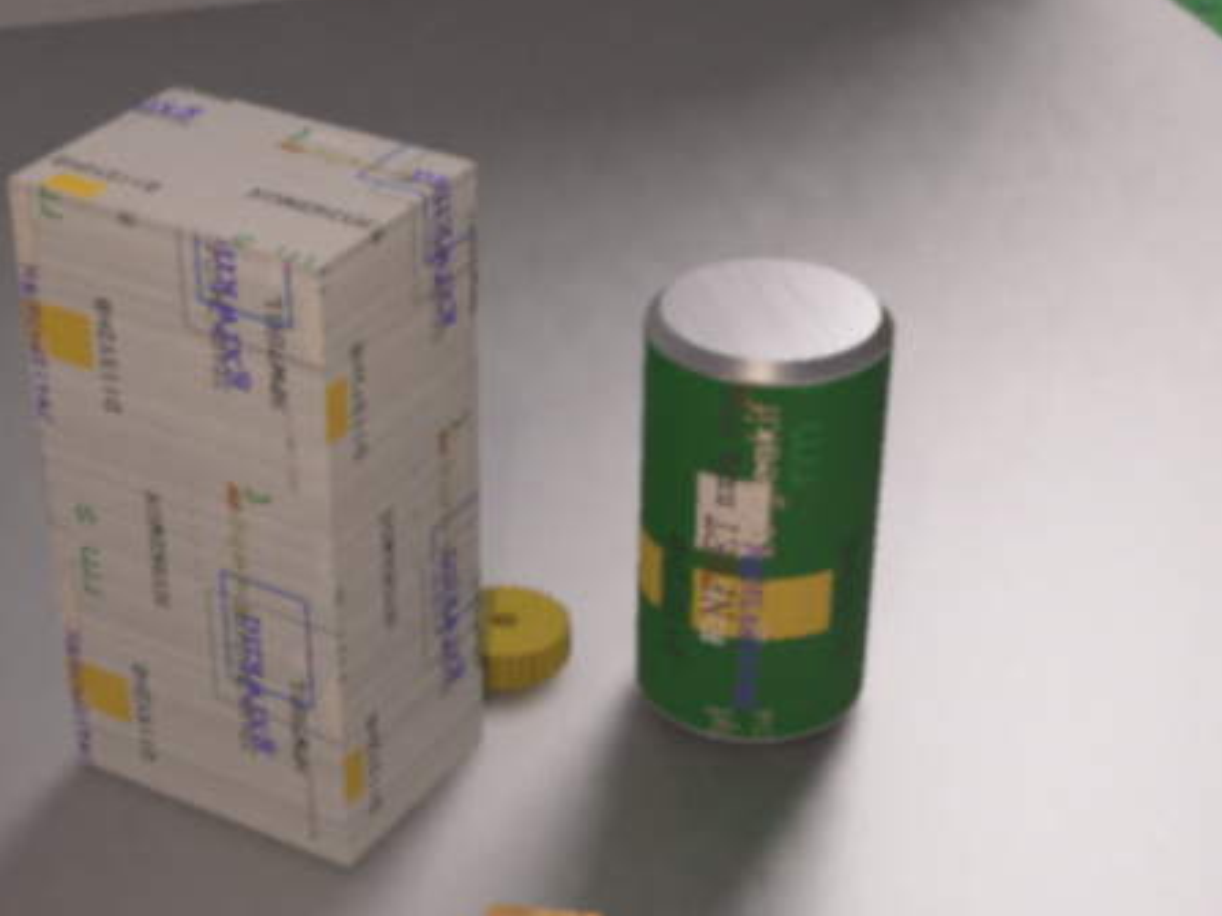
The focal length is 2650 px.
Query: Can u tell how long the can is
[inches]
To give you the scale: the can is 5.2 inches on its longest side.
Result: 5.2 inches
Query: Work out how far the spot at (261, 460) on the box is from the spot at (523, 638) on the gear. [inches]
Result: 5.8 inches
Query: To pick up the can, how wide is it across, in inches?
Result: 2.5 inches
